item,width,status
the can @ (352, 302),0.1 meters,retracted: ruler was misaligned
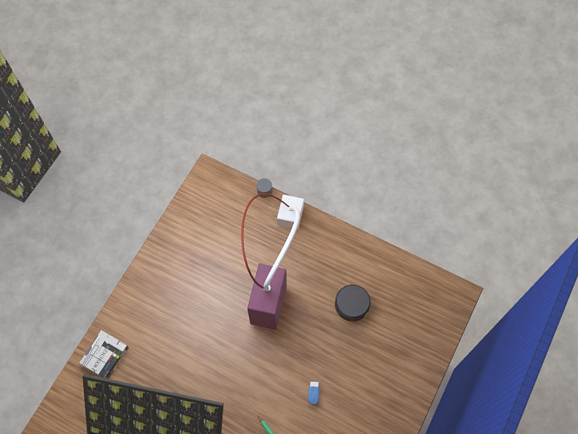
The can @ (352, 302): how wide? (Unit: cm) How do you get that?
Distance from the camera ≈ 180.2 cm
Edge pixels: (335, 298), (369, 307)
Span in pixels = √((369 − 335)² + (307 − 298)²) = 35 px
Focal length ≈ 750 px
Real span = distance from the camera × span in pixels / focal length = 180.2 × 35 / 750 = 8.4 cm
